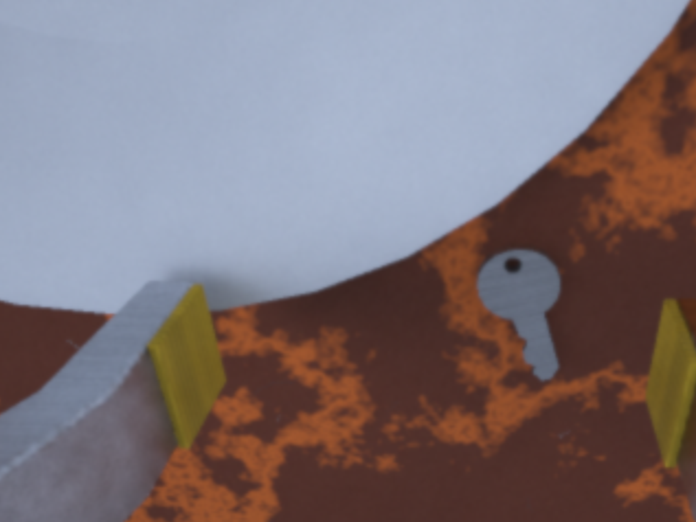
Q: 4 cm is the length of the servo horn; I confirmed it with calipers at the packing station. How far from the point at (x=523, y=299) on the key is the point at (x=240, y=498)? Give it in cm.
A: 10.4 cm
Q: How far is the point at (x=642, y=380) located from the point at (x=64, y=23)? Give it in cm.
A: 14.3 cm
